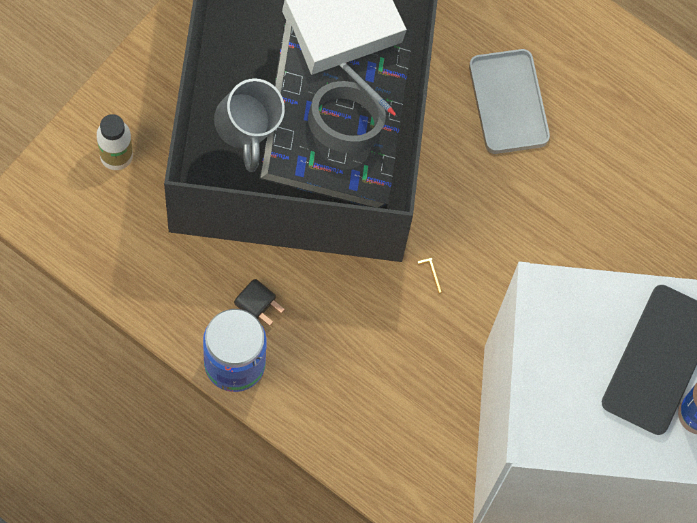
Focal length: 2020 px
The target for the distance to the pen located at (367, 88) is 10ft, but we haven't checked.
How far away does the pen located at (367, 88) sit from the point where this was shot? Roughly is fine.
Around 8ft.
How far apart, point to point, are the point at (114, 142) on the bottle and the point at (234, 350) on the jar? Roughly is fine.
Roughly 1ft.
